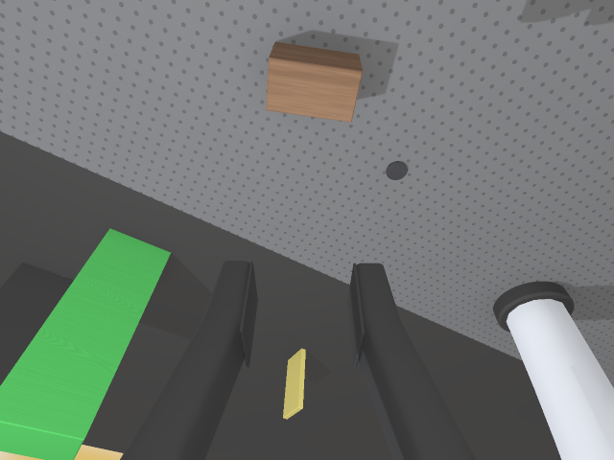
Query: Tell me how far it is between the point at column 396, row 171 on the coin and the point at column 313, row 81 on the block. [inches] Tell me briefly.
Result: Straight line: 5.3 inches.
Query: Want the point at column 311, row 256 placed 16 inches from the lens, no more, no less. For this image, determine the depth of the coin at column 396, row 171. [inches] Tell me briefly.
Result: Maybe 13.8 inches.
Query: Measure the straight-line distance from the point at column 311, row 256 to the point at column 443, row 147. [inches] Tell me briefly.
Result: Around 7.6 inches.
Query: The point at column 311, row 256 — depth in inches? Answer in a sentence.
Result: That's 17.2 inches.
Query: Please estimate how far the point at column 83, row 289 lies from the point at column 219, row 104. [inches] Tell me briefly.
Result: Around 55.1 inches, point to point.
